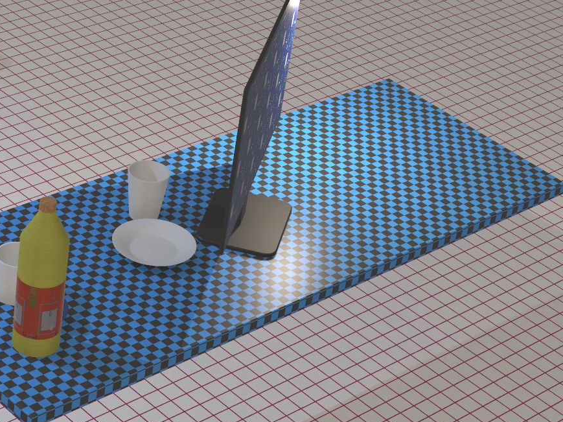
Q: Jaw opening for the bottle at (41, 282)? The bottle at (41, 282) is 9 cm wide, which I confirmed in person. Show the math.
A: Real size = 9.0 cm (from the question)
Answer: 9.0 cm
